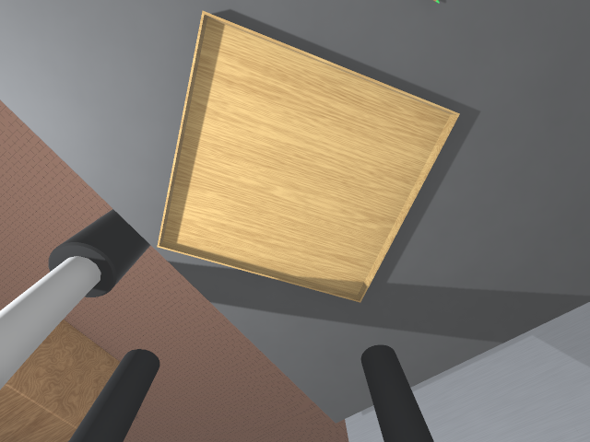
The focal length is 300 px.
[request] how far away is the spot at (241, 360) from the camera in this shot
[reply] The spot at (241, 360) sits about 161.7 centimeters away.
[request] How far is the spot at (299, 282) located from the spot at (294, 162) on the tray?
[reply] Straight line: 17.4 centimeters.
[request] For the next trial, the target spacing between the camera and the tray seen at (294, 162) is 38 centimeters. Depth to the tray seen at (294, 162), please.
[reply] Depth: 38.1 centimeters.
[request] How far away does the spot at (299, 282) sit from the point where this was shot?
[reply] The camera is 44.1 centimeters from the spot at (299, 282).
